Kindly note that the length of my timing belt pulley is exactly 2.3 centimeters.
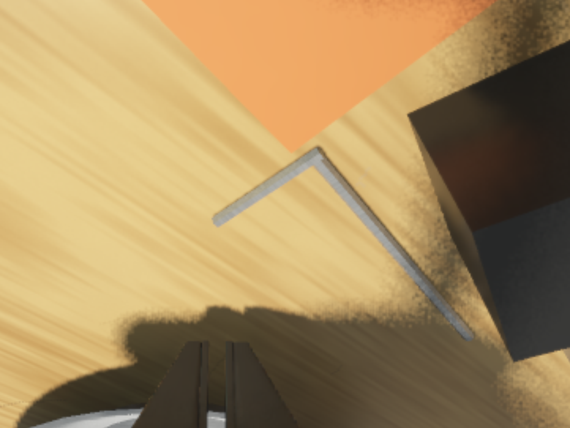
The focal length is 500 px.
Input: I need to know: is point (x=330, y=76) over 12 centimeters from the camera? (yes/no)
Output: No
